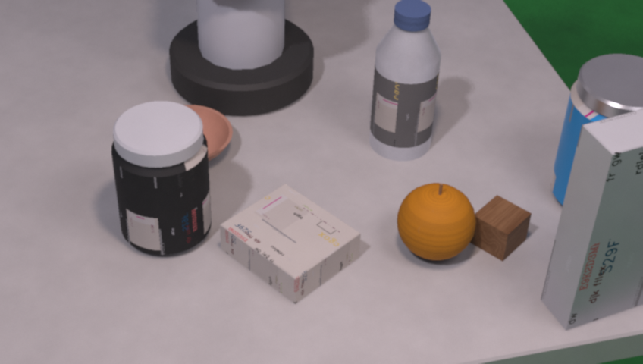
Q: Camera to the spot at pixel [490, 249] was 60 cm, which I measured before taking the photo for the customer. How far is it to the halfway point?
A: 30 cm
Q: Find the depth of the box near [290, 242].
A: 57.6 cm
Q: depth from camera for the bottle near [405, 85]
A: 62.7 cm
